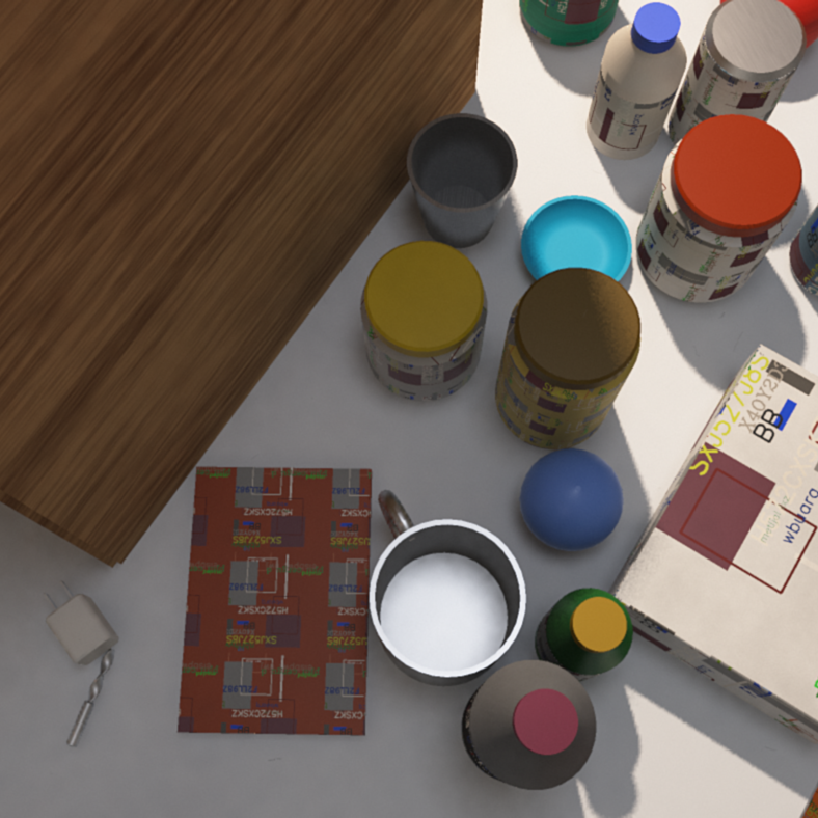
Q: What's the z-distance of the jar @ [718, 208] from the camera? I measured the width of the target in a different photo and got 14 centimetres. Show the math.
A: True size ≈ 8.3 cm
Opposite edges: (662, 171), (772, 244)
Size in pixels = √((772 − 662)² + (244 − 171)²) = 132 px
Focal length ≈ 1130 px
Depth = focal length × true size ÷ size in pixels = 1130 × 8.3 ÷ 132 = 71.1 cm
